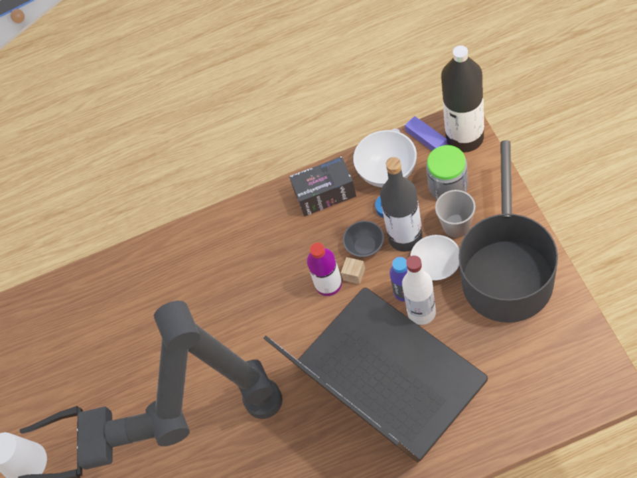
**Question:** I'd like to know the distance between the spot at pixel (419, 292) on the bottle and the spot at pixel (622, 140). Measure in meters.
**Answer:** 1.25 m

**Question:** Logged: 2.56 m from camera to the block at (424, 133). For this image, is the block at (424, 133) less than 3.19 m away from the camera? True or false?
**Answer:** true

